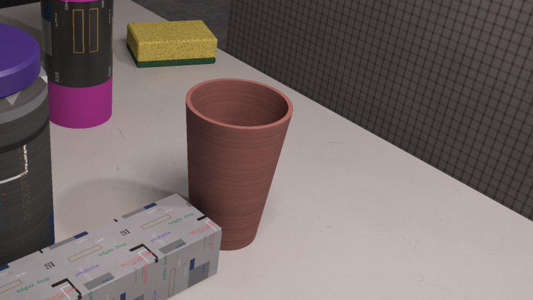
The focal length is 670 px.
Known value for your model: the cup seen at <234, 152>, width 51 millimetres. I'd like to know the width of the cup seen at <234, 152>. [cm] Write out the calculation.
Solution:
True size = 5.1 cm (given)
There's nothing to calculate: the width is 5.1 cm.
